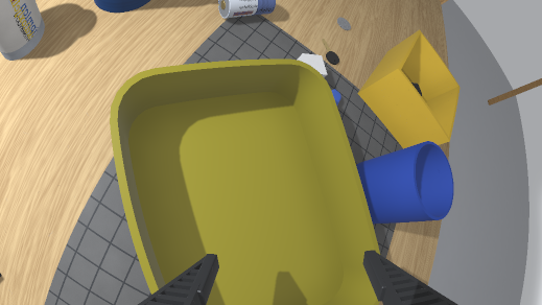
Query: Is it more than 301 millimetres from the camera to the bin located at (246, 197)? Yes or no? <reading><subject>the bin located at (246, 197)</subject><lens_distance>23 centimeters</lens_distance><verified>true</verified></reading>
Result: no
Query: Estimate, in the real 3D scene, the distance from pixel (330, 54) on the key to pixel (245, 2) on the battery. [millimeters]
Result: 134 millimetres
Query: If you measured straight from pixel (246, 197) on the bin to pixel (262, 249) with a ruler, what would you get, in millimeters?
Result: 50 millimetres
